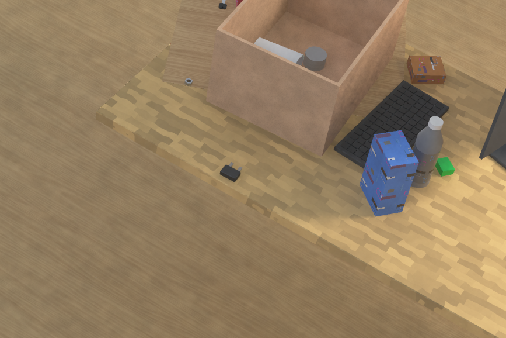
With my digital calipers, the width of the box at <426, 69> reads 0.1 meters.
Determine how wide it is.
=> 0.1 meters
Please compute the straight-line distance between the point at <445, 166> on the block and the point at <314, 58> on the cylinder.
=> about 0.5 meters
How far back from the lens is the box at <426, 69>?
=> about 3.4 meters
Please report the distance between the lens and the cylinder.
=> about 3.3 meters
